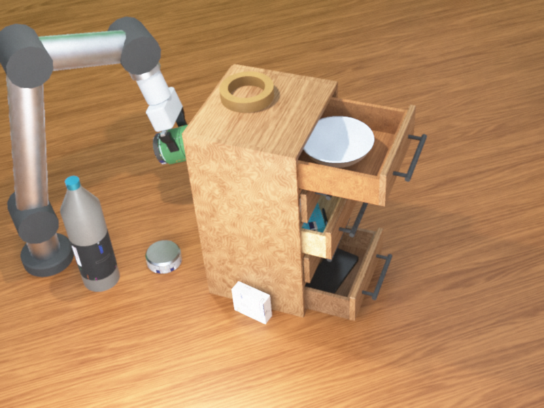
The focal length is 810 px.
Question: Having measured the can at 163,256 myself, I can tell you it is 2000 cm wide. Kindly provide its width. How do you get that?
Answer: 2000 cm can't be right, so I'll go by the picture.
Distance from the camera ≈ 193.3 cm
Opposite edges: (146, 260), (180, 253)
Apparent size = √((180 - 146)² + (260 - 253)²) = 35 px
Actual size = distance from the camera × apparent size / focal length = 193.3 × 35 / 810 = 8.4 cm
